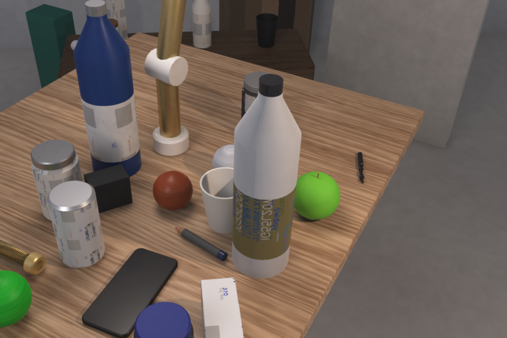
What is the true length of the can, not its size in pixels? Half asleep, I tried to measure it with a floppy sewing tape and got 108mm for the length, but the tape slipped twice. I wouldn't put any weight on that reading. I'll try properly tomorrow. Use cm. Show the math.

Depth ~ 83.2 cm
Endpoints: (68, 181), (85, 267)
Apparent size = sqrt((85 - 68)**2 + (267 - 181)**2) = 88 px
Focal length ~ 570 px
Real size = depth * apparent size / focal length = 83.2 * 88 / 570 = 12.8 cm
